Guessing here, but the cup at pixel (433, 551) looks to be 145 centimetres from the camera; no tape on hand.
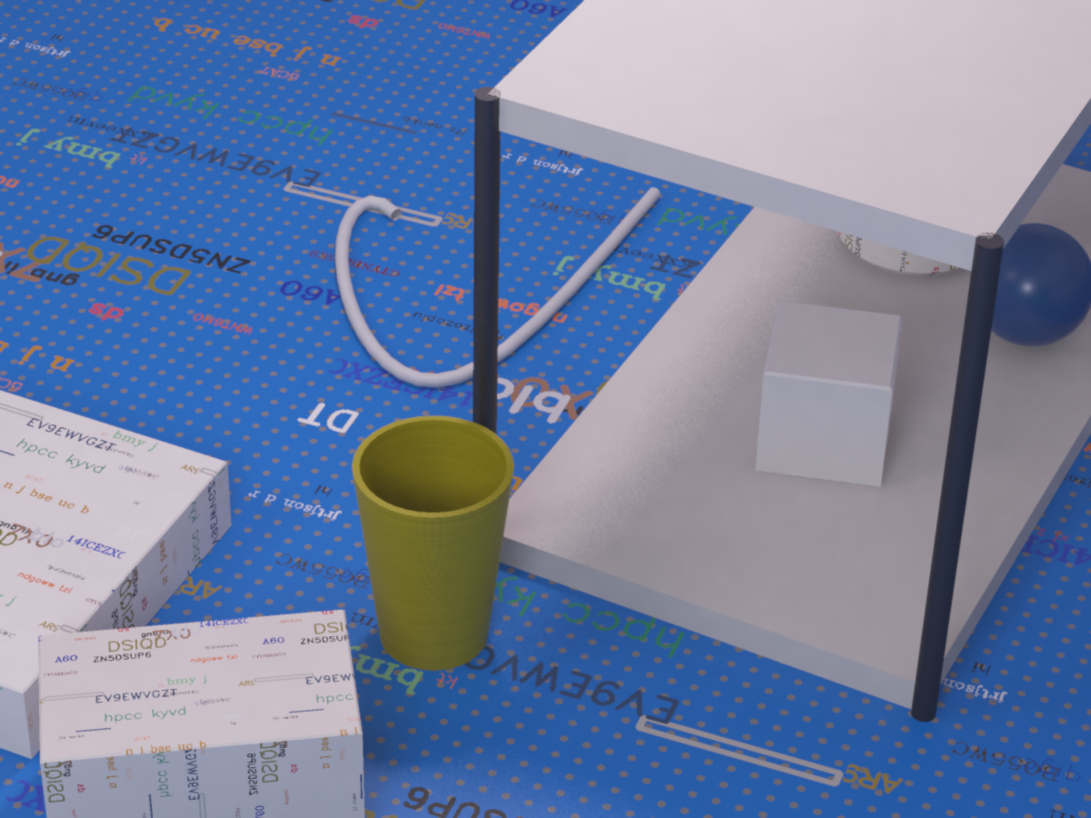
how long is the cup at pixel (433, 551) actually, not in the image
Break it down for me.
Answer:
Distance from the camera ≈ 120.2 cm
Edges: (402, 662), (440, 416)
Size in pixels = √((440 − 402)² + (662 − 416)²) = 249 px
Focal length ≈ 2840 px
Physical size = distance from the camera × size in pixels / focal length = 120.2 × 249 / 2840 = 10.5 cm
